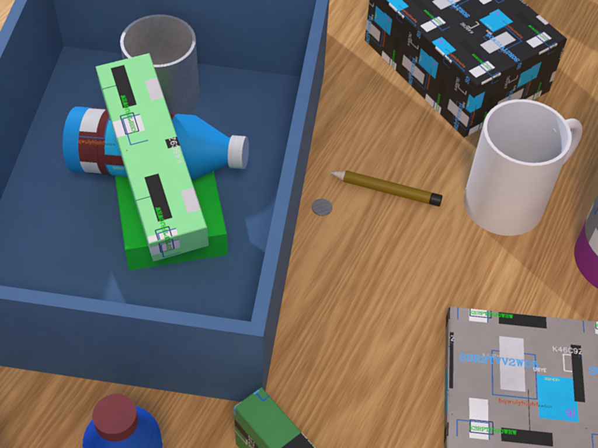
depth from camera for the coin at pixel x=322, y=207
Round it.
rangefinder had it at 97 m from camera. It looks closer to 97 cm, so I'd double-check that 97 m.
